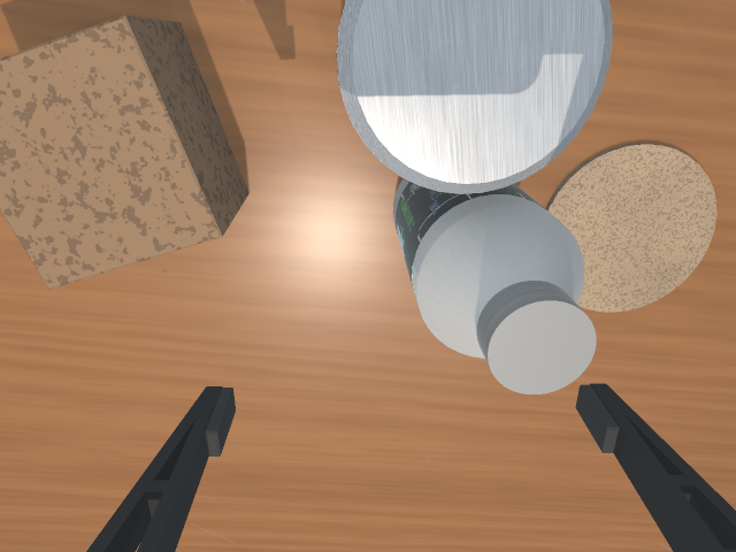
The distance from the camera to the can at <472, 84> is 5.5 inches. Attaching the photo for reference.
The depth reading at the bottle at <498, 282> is 6.1 inches.
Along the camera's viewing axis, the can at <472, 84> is 5.5 inches out.
